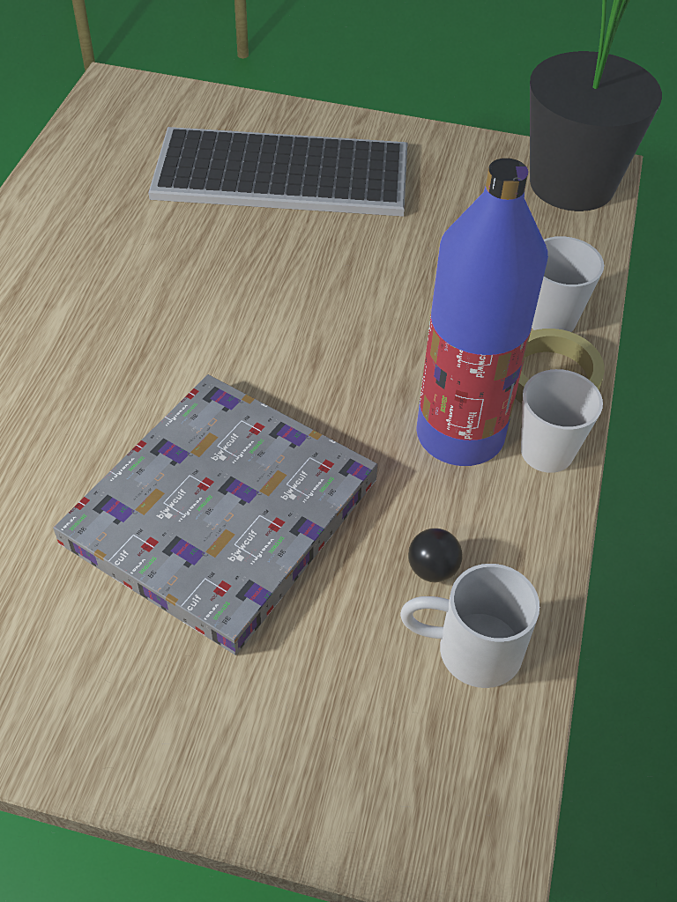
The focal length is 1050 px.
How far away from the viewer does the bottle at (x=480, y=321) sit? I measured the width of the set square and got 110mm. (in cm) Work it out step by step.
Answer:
Physical span: about 8.5 cm
Endpoints: (432, 300), (531, 322)
Span in the image = sqrt((531 - 432)^2 + (322 - 300)^2) = 101 px
Depth = focal length * physical span / span in the image = 1050 * 8.5 / 101 = 88.4 cm
